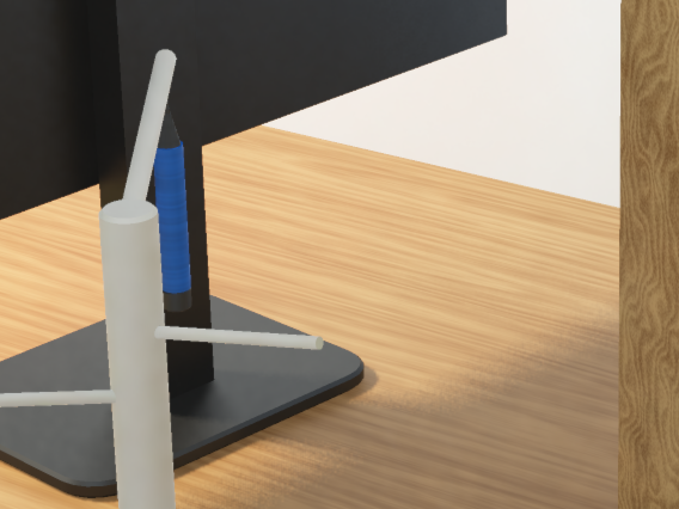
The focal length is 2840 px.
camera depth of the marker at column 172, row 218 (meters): 1.45
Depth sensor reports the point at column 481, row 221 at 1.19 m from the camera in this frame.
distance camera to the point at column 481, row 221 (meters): 1.19
